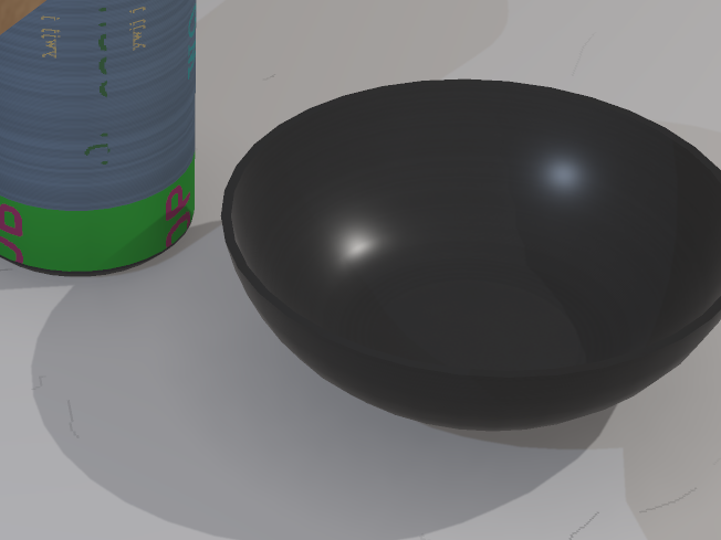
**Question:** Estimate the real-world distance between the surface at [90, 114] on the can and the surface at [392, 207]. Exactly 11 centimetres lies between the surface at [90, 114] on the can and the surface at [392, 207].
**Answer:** 11 centimetres

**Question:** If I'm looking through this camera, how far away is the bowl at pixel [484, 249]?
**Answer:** ~94.8 centimetres

